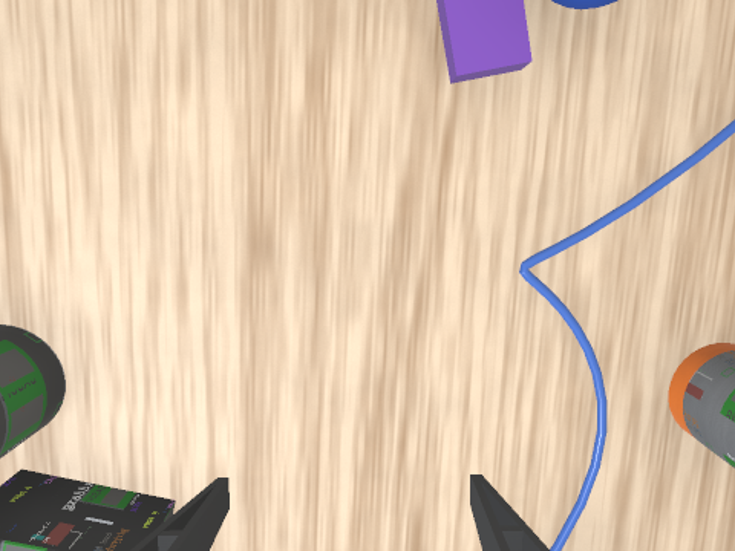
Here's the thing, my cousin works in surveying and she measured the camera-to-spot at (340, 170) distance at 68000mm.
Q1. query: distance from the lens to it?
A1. About 295mm, going by the photo. Is 68000mm a typo?

